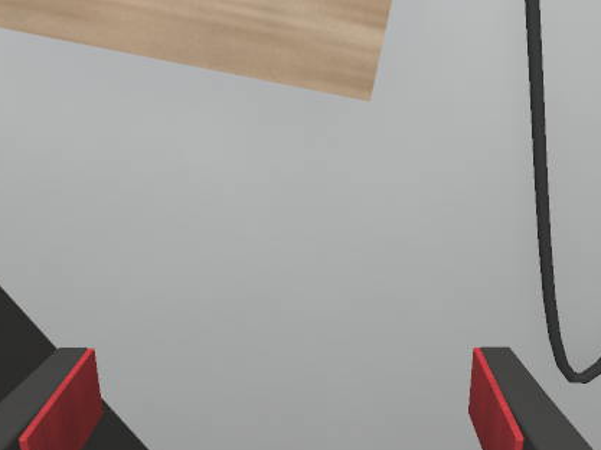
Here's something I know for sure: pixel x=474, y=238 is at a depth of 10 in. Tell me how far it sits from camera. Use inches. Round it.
10 in
